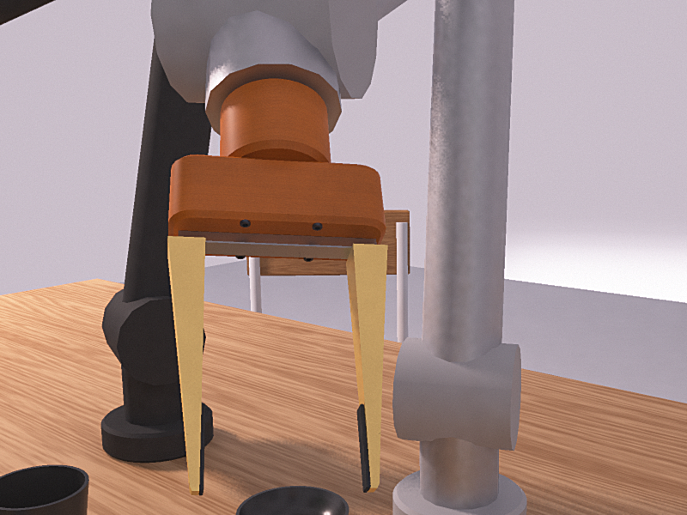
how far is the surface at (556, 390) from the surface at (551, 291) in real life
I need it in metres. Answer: 4.071 m
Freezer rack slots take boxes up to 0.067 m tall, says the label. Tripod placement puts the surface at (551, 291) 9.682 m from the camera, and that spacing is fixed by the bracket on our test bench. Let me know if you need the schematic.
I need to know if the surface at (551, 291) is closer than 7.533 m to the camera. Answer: Nope
